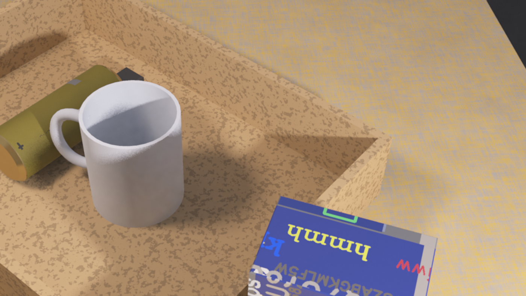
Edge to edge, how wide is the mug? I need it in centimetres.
9.3
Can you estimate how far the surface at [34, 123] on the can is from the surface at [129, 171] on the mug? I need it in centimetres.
12.3
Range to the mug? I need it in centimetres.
61.3
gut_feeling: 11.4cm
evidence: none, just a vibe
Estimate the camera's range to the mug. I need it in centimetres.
61.3
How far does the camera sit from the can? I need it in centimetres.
67.6
